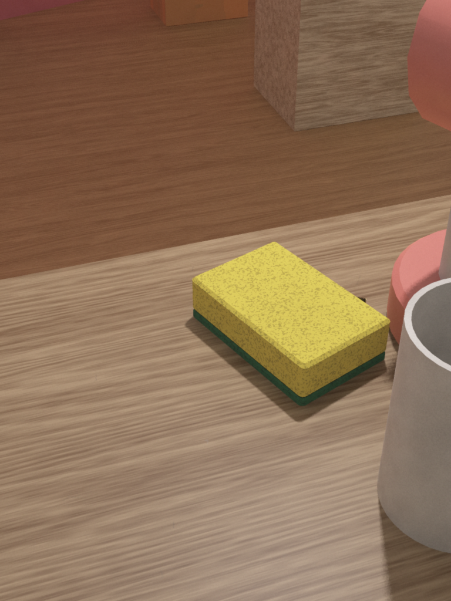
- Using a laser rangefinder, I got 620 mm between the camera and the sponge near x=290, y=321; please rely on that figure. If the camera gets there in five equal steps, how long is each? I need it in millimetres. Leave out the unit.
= 124
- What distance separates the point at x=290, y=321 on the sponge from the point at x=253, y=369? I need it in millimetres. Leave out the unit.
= 48
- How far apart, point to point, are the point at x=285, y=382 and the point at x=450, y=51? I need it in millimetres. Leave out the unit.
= 247
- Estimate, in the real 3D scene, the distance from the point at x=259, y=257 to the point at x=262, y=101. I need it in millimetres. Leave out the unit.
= 2802
